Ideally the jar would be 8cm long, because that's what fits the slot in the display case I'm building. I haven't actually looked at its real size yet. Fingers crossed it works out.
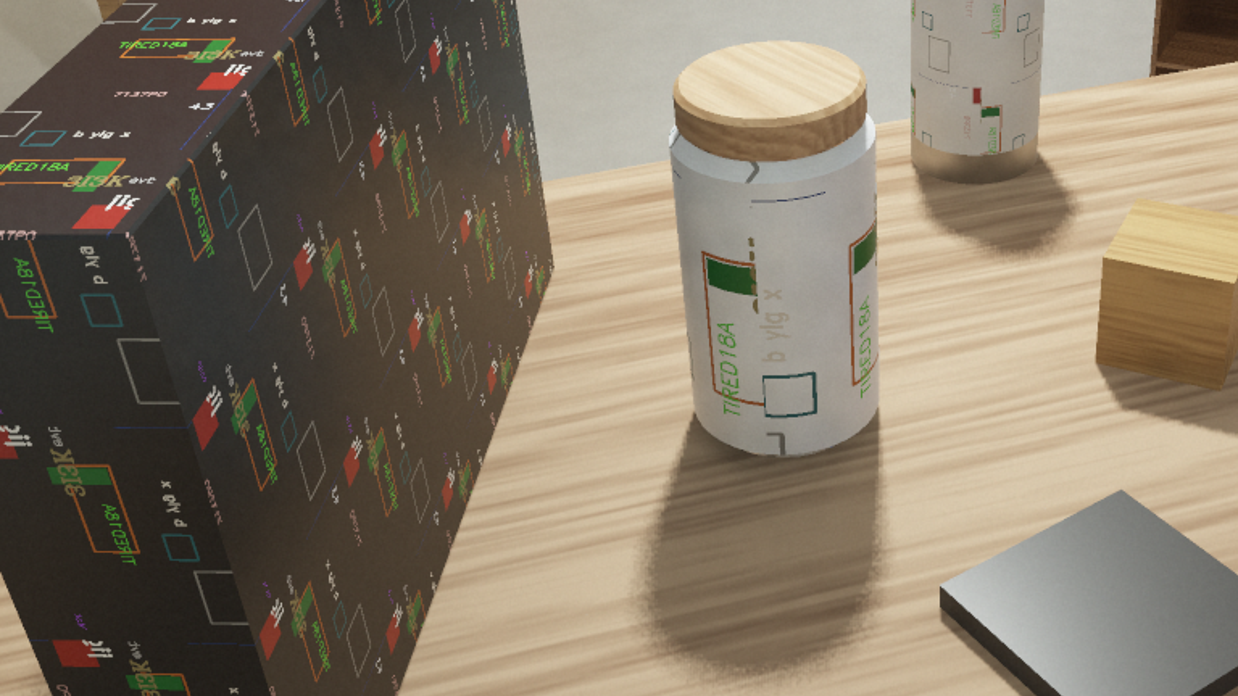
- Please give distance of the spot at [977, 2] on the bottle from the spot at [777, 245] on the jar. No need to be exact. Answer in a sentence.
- Measured in 3D, the distance from the spot at [977, 2] on the bottle to the spot at [777, 245] on the jar is 21cm.
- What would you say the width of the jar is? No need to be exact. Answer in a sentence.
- The physical width of the jar comes out to 6cm.
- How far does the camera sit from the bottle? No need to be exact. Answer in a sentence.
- The bottle sits 66cm from the camera.
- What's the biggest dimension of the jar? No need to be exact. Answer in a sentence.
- The true length of the jar, not its pixel size, is 14cm.
